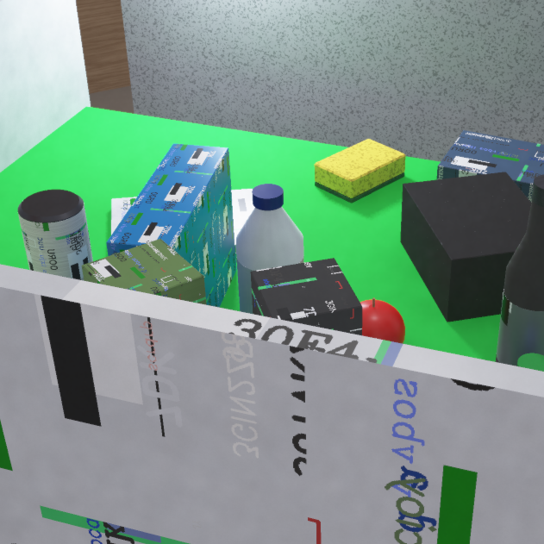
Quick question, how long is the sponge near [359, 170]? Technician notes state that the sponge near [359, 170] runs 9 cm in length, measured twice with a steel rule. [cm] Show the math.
Actual size = 9.0 cm, as given
No estimate is needed, so the answer is 9.0 cm.
